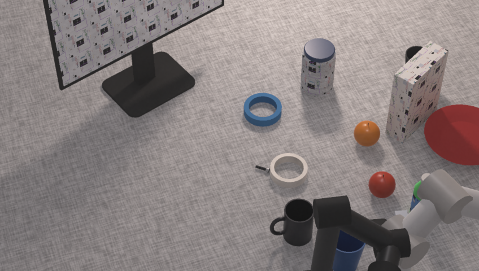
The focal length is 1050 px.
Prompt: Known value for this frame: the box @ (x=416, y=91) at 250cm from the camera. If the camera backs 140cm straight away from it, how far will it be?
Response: 390cm

